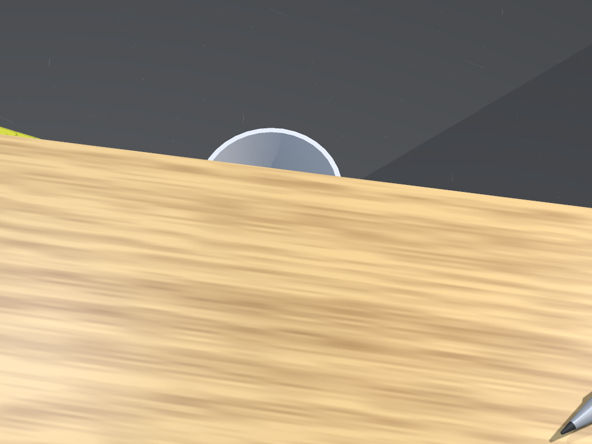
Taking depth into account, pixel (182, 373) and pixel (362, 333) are 66 mm apart.
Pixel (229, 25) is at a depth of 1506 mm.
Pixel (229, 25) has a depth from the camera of 1506 mm.
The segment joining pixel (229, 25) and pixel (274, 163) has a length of 989 mm.
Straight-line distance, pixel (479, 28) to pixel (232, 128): 453 mm.
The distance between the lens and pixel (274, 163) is 567 mm.
